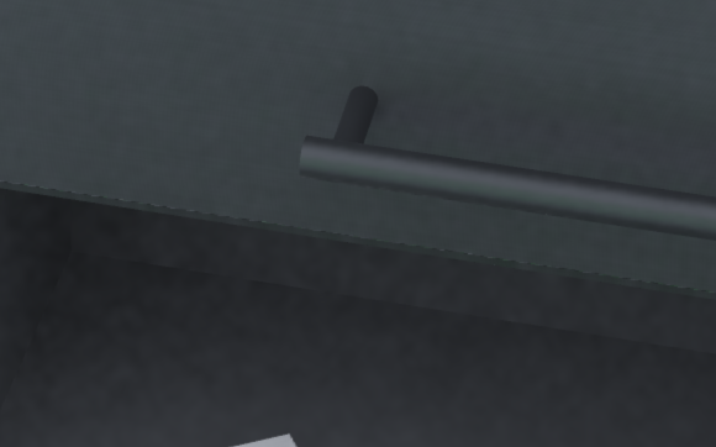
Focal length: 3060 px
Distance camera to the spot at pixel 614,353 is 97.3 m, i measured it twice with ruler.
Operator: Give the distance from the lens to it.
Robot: Roughly 97.3 cm. The 97.3 m figure must have the wrong number or unit.
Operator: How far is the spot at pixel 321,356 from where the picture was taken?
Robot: about 96.5 cm
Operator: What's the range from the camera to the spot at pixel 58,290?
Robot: about 98.5 cm
